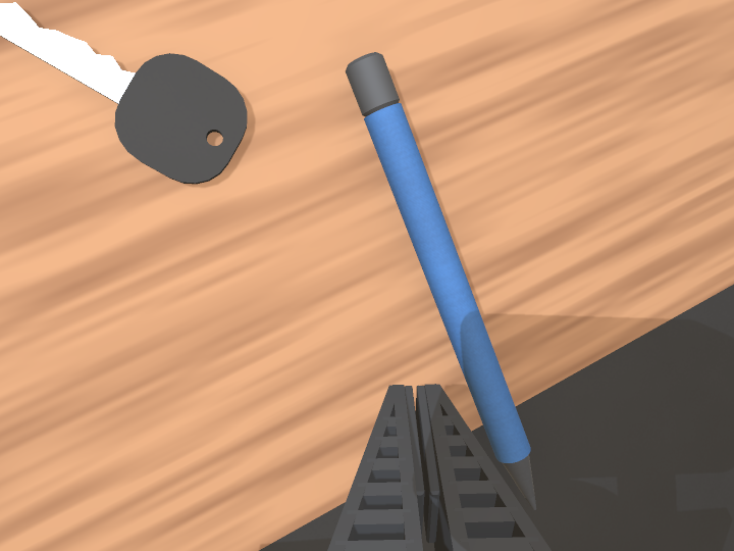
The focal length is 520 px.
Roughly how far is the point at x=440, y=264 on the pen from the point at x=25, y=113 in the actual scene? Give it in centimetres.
That's roughly 10.6 centimeters.
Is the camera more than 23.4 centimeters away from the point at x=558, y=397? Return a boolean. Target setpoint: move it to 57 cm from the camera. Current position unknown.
False.
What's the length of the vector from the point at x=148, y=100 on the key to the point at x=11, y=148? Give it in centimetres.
Approximately 3.3 centimeters.
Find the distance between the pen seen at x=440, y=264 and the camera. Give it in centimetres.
It's 13.6 centimeters away.
